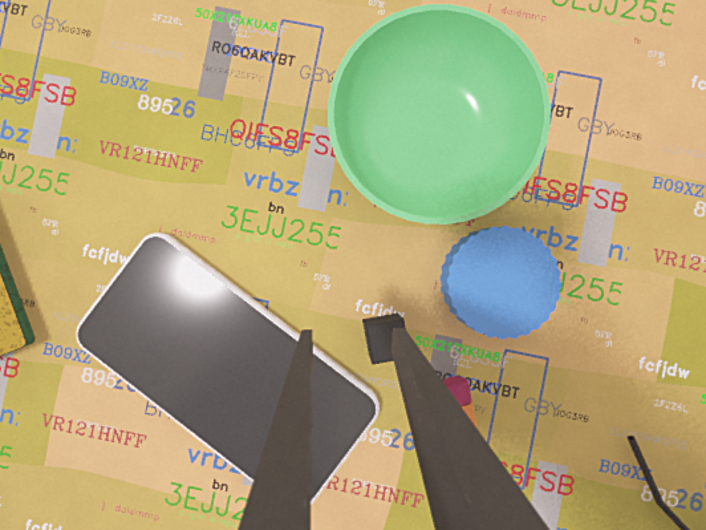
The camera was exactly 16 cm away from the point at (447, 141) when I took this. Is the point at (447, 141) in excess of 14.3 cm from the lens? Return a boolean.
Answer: True
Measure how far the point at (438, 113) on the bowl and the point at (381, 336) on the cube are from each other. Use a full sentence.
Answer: A string stretched from the point at (438, 113) on the bowl to the point at (381, 336) on the cube would measure 9.9 cm.
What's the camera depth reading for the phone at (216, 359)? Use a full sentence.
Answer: In camera coordinates, the phone at (216, 359) has a depth of 15.4 cm.
